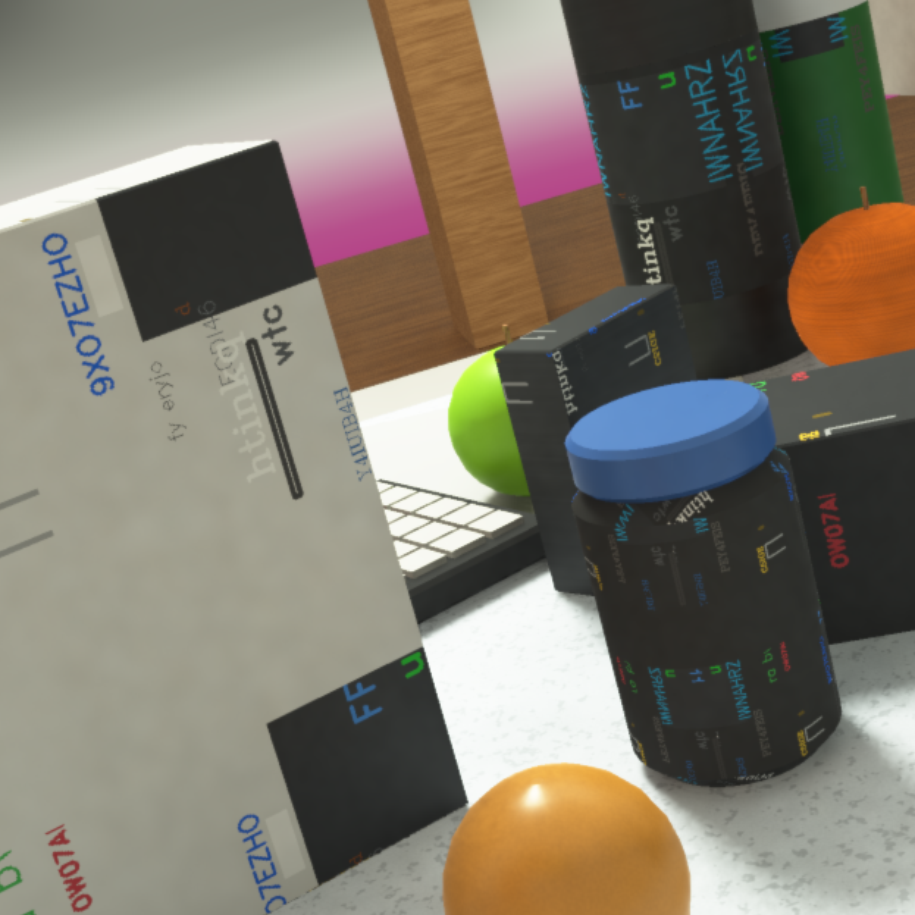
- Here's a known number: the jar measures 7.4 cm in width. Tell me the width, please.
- 7.4 cm
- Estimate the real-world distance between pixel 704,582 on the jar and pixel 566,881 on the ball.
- about 13.5 cm
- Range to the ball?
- about 44.7 cm
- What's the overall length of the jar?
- about 14 cm
